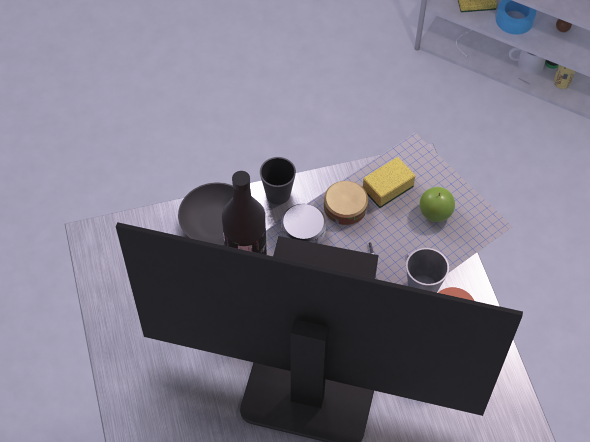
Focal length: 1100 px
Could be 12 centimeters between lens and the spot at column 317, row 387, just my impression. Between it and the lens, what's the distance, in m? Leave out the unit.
1.85
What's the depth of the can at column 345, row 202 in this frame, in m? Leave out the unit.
2.11
